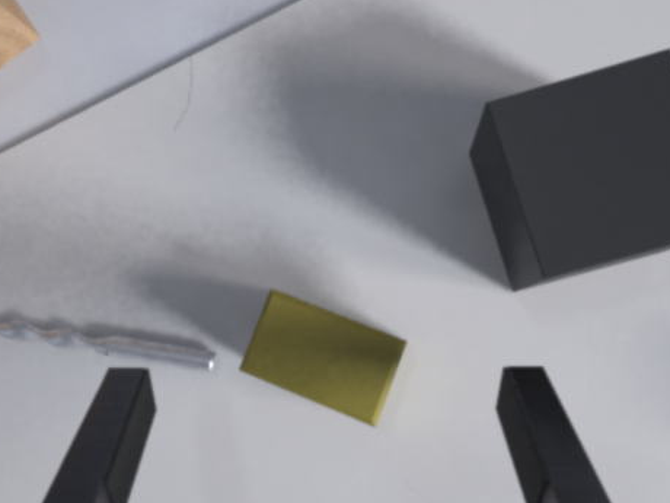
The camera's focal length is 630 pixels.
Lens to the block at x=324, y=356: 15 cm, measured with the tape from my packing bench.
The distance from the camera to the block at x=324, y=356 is 15 cm.
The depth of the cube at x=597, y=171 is 13 cm.
